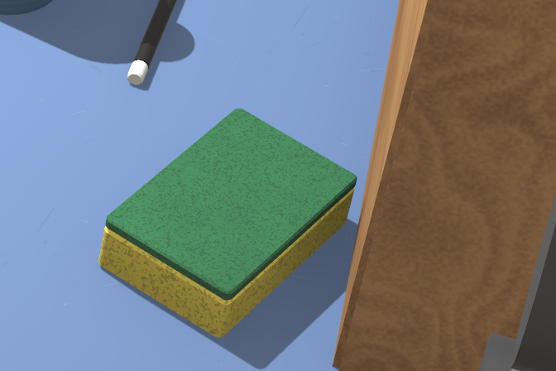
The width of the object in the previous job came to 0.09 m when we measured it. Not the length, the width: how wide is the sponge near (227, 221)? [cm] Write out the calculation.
Depth ≈ 141.8 cm
Edge pixels: (173, 161), (282, 280)
Size in pixels = √((282 − 173)² + (280 − 161)²) = 161 px
Focal length ≈ 2930 px
True size = depth × size in pixels ÷ focal length = 141.8 × 161 ÷ 2930 = 7.8 cm
